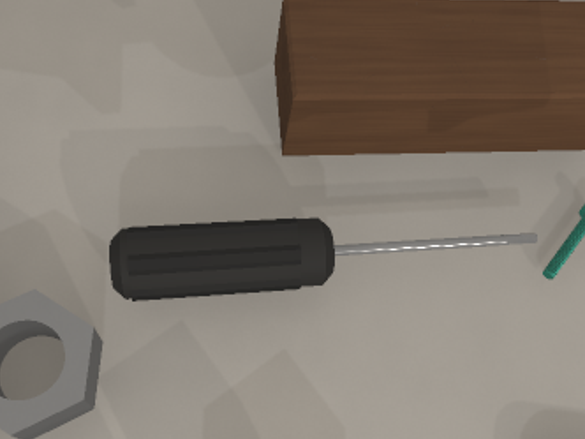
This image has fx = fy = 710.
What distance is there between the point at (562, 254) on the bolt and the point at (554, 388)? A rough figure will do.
The distance is about 4 centimetres.
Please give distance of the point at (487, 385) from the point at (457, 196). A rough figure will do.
About 6 centimetres, straight-line.
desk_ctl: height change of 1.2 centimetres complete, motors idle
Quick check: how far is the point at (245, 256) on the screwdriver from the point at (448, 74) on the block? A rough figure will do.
About 8 centimetres apart.
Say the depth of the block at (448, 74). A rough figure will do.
Roughly 20 centimetres.
